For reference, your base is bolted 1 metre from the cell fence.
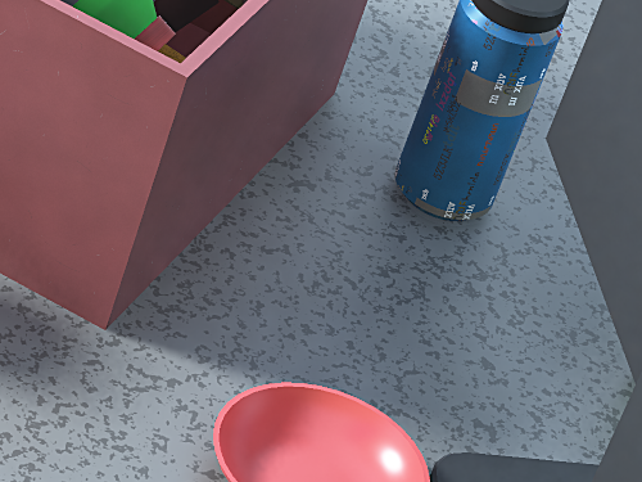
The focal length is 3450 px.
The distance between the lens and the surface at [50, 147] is 1.8 metres.
